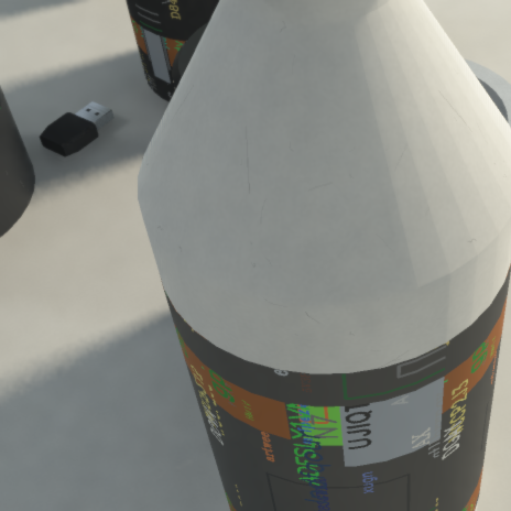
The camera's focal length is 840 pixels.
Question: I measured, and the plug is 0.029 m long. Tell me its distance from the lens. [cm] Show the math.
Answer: Physical size = 2.9 cm (as stated)
Opposite edges: (49, 148), (106, 107)
Size in the image = sqrt((106 - 49)^2 + (148 - 107)^2) = 70 px
Distance = focal length * physical size / size in the image = 840 * 2.9 / 70 = 34.8 cm
